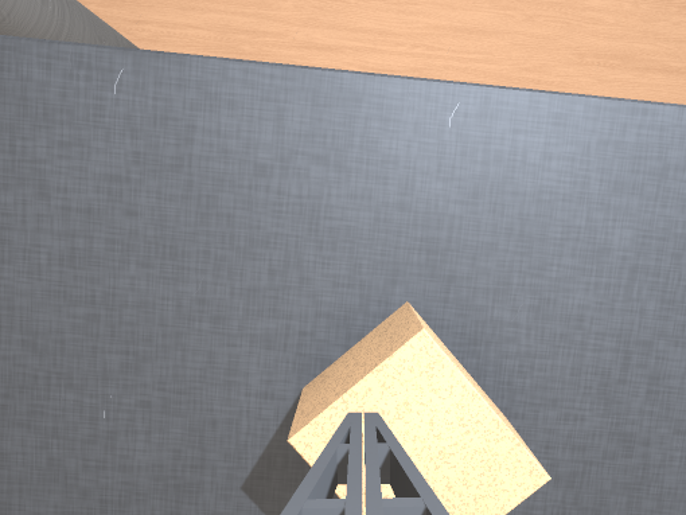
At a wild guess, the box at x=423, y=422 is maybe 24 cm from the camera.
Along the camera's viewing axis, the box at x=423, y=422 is 22.3 cm out.
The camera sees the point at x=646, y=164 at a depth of 28 cm.
